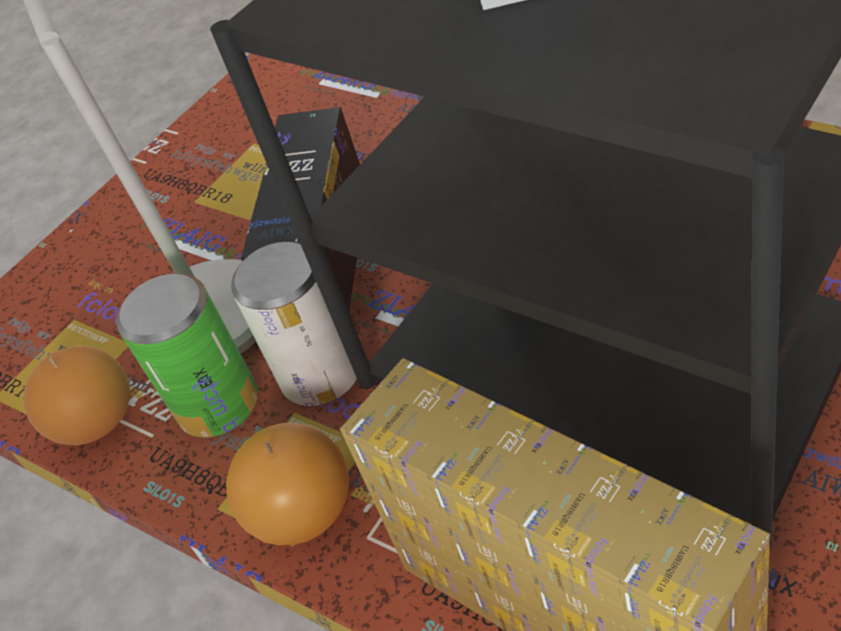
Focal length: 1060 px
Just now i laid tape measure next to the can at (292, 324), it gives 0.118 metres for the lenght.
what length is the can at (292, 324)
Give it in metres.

0.118 metres.

